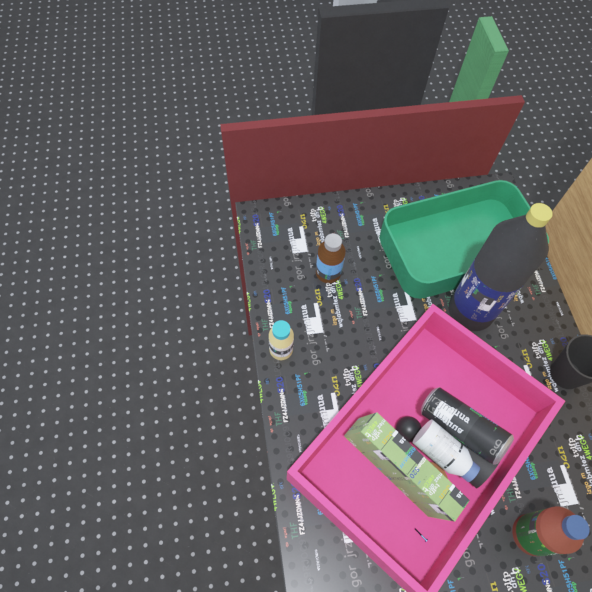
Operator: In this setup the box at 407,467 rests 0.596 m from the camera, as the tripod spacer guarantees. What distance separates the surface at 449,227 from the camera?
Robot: It's 0.871 m away.
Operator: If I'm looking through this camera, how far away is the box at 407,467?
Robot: According to the information above, 0.596 m.
